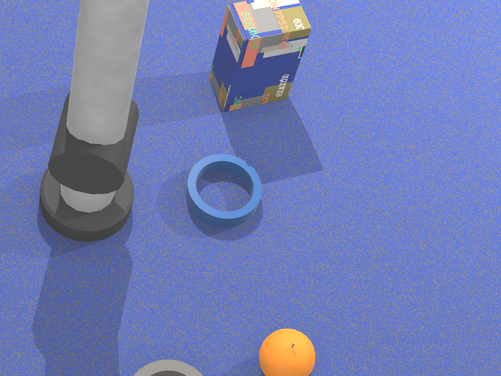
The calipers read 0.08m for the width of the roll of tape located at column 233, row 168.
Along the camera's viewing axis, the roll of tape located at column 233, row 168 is 1.42m out.
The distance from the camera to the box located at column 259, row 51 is 1.38m.
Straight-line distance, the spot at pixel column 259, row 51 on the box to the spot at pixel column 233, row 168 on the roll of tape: 0.13m.
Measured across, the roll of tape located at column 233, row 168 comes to 0.08m.
